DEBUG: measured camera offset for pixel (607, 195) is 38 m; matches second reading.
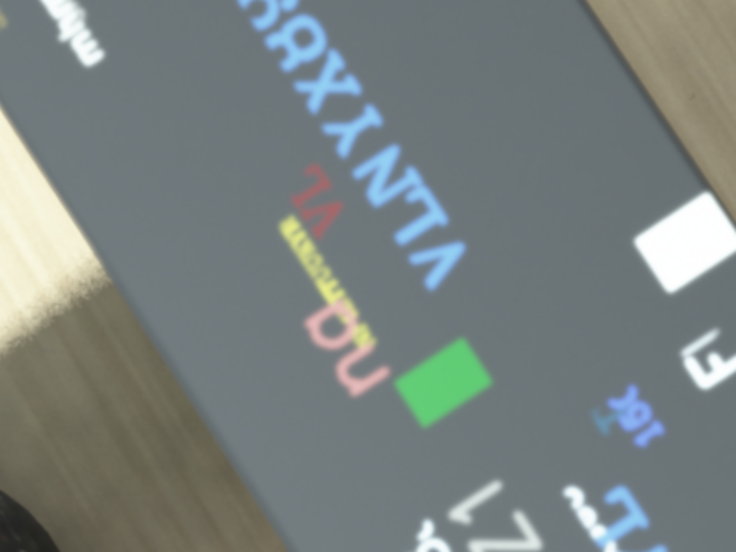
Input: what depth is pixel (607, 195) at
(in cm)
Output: That 38 m doesn't fit this picture. I'd estimate 38.1 cm.
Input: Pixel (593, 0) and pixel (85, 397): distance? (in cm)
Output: 11.1 cm
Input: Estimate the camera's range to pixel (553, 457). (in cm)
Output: Its depth is about 37.8 cm.
